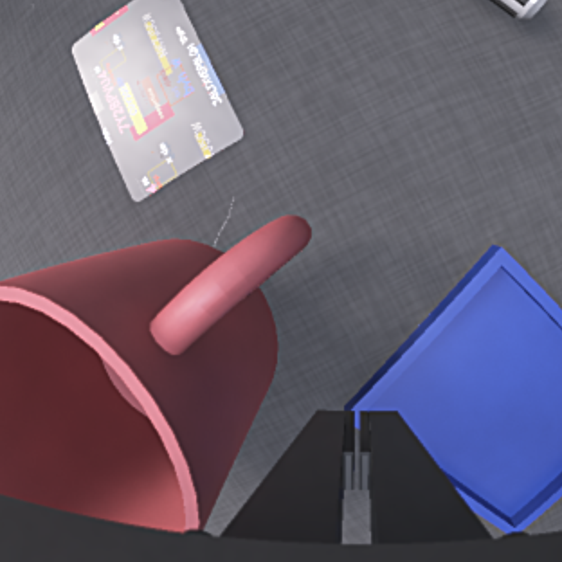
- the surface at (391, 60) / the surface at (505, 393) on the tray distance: 0.142m.
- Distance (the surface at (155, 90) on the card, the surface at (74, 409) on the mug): 0.131m.
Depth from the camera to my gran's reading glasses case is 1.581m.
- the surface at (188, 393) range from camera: 0.091m.
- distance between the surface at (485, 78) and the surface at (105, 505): 0.208m.
